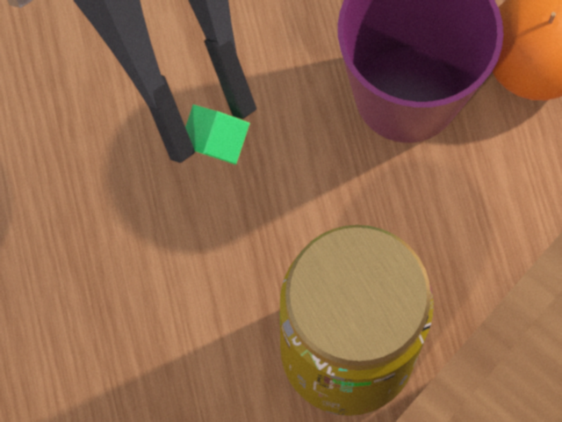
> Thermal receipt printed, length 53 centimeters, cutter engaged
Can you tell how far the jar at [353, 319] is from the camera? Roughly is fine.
Its depth is about 71 centimeters.
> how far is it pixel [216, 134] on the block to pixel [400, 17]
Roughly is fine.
It comes to 24 centimeters.
